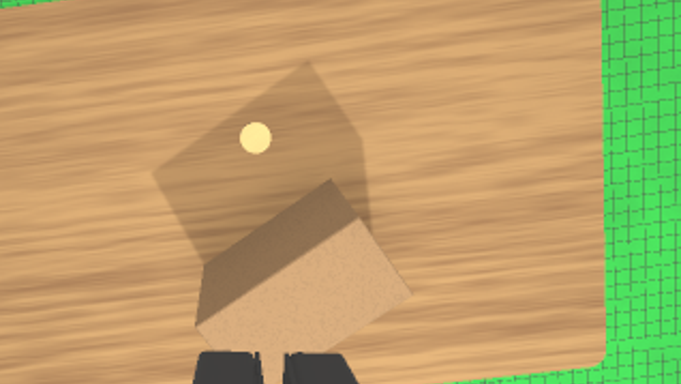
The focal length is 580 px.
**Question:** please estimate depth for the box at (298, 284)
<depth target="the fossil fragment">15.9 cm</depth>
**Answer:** 31.6 cm

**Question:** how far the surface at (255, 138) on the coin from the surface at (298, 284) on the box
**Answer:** 11.6 cm

